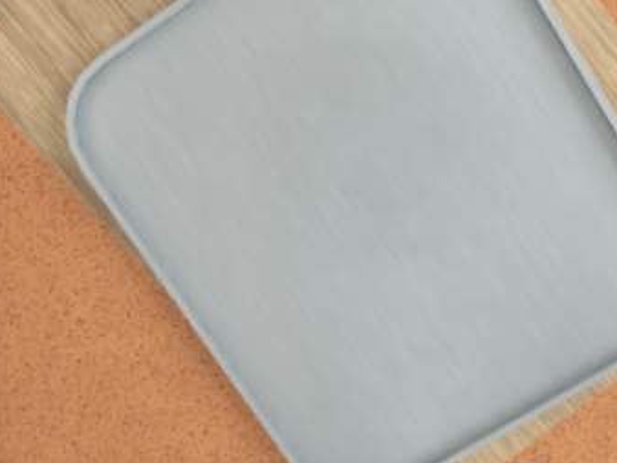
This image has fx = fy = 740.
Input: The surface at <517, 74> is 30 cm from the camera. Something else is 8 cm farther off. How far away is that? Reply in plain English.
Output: That comes to 38 cm.
